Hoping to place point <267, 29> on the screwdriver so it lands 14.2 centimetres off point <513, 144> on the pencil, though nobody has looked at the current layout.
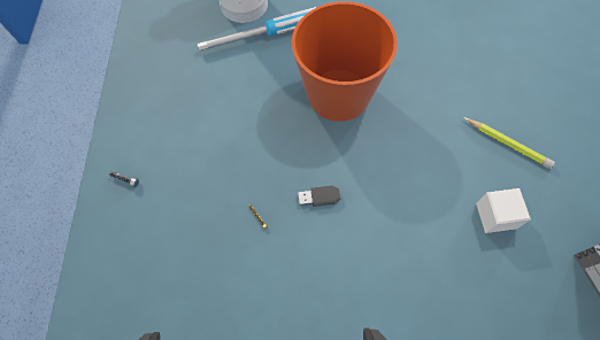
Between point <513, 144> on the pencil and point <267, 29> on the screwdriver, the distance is 27.8 centimetres.
